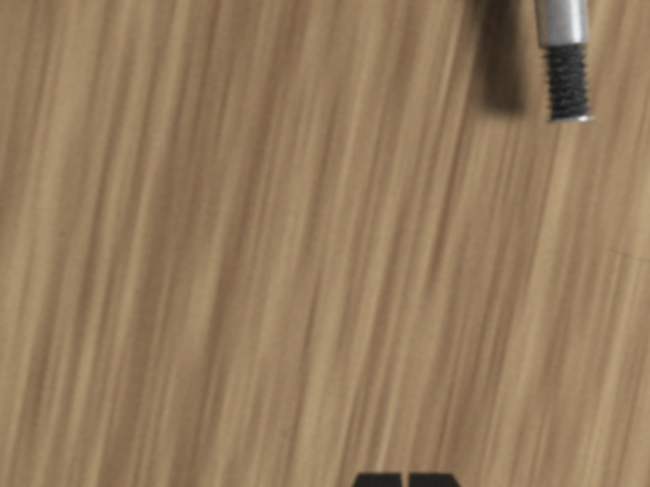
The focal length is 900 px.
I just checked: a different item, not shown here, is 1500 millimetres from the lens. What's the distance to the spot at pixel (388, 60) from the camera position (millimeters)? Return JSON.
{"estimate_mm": 211}

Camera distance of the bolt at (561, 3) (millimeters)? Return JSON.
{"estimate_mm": 198}

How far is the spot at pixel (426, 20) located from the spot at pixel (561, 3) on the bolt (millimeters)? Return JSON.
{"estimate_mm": 32}

